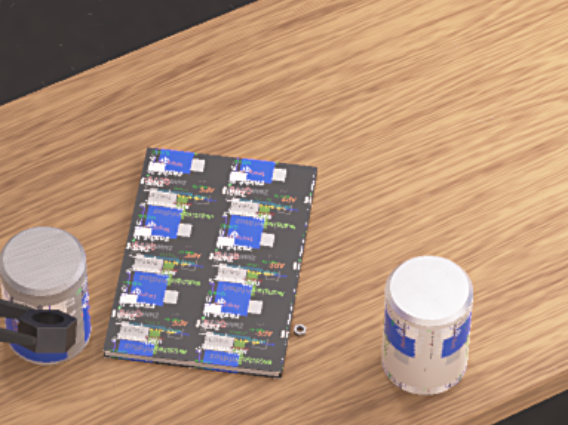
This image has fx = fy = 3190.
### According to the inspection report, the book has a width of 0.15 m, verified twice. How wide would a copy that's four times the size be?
0.6 m

